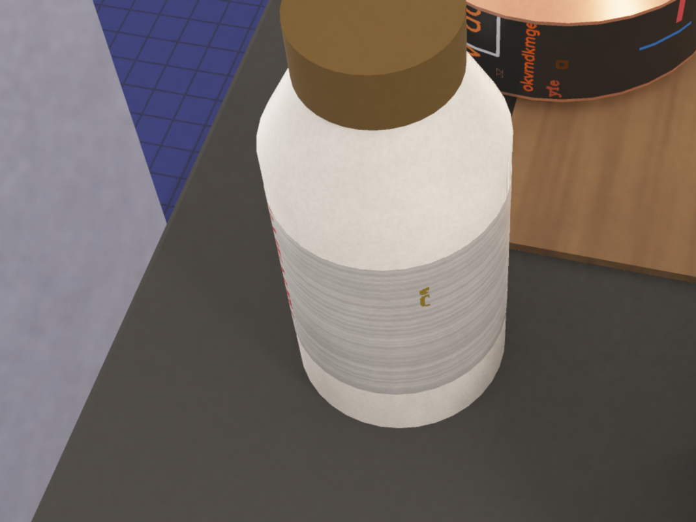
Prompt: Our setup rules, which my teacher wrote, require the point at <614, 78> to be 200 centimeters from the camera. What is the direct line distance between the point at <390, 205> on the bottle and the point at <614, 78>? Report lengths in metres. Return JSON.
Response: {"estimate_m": 0.116}

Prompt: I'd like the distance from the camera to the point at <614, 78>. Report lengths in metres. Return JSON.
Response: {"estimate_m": 0.309}

